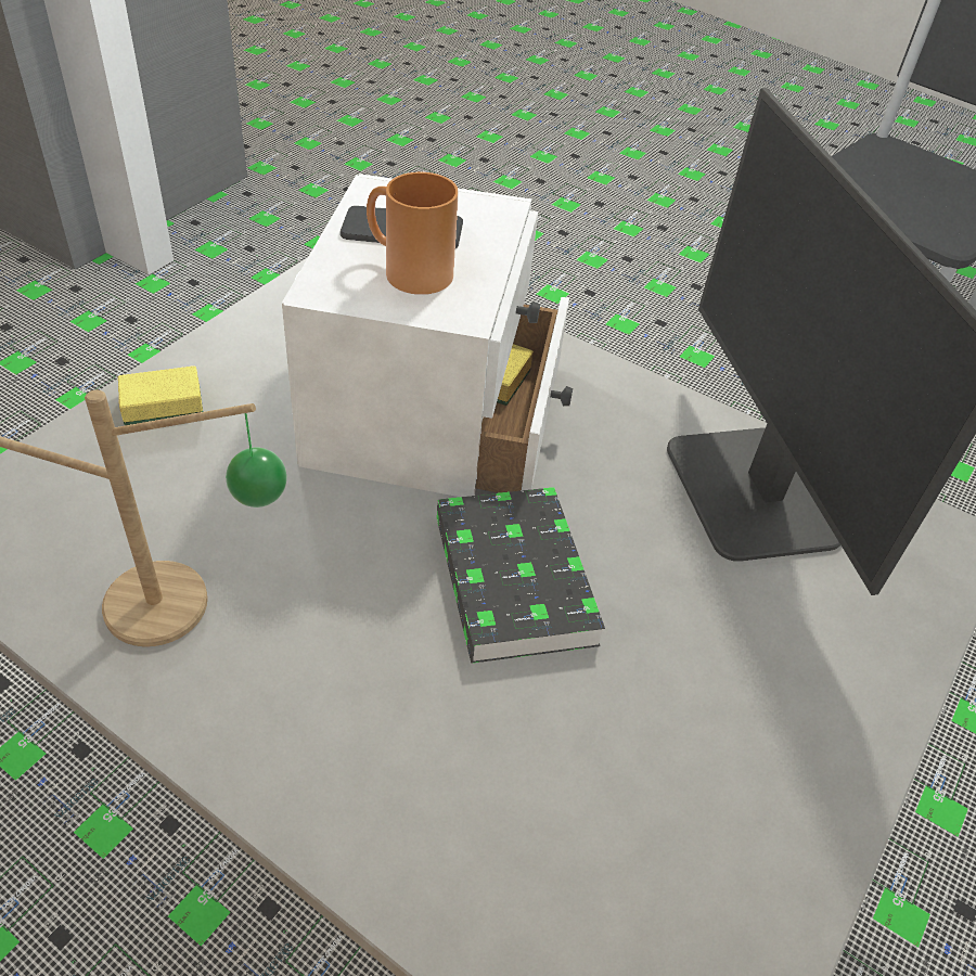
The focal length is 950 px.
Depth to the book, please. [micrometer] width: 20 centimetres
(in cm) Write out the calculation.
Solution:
Actual size = 20.0 cm (as stated)
Opposite edges: (454, 588), (579, 558)
Size in the image = √((579 - 454)² + (588 - 558)²) = 129 px
Distance = focal length · actual size / size in the image = 950 · 20.0 / 129 = 147.3 cm
